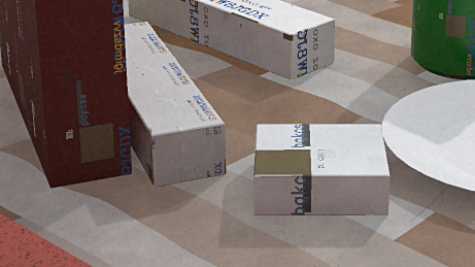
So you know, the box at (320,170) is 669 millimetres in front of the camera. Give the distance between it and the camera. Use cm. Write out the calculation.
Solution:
Depth ≈ 66.9 cm, as given
So the depth is 66.9 cm.
